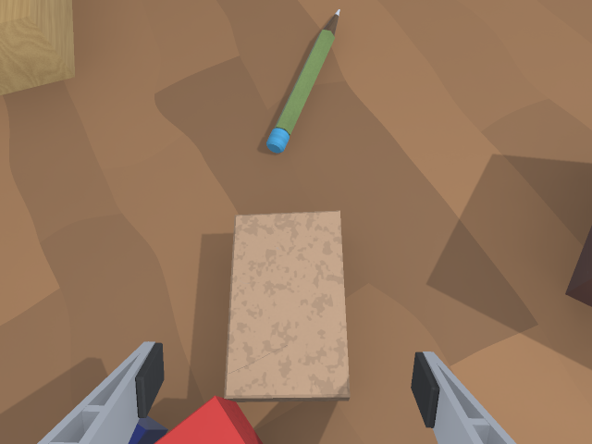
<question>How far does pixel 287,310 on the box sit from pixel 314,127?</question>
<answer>approximately 9.1 cm</answer>
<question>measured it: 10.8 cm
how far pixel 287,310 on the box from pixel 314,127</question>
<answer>10.8 cm</answer>
